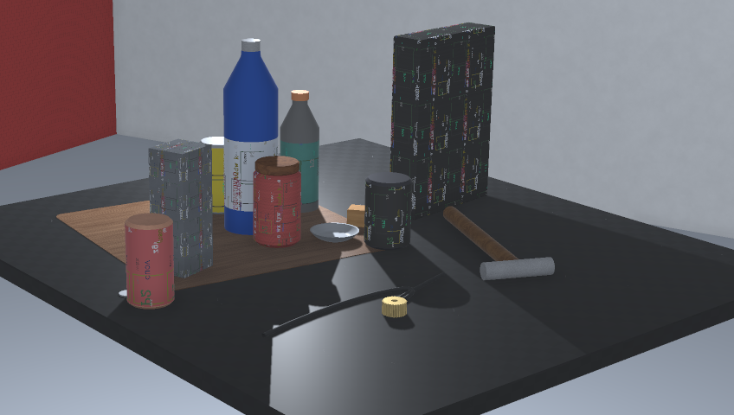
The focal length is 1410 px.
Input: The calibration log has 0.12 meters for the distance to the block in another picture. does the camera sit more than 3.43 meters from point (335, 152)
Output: no
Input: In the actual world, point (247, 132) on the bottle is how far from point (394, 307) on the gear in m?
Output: 0.45
